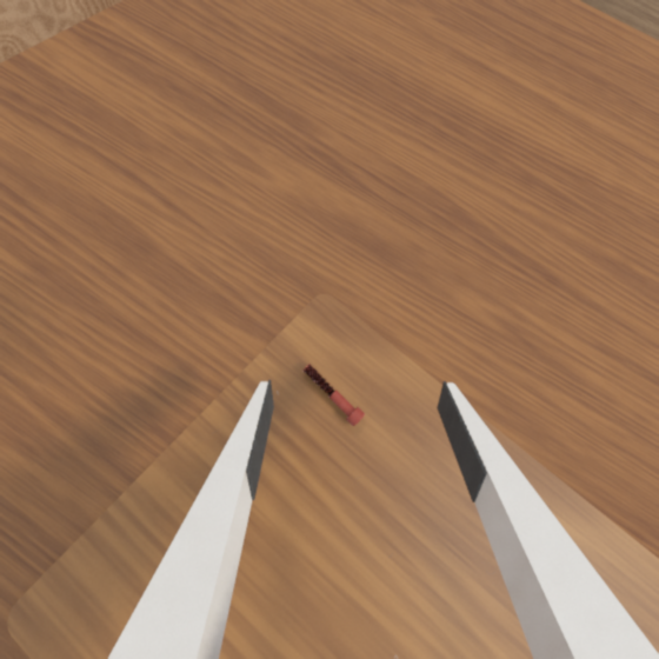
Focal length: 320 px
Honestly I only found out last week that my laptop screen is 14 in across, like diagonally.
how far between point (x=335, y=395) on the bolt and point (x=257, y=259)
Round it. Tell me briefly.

About 4 in.

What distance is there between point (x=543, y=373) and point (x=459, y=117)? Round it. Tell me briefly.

9 in

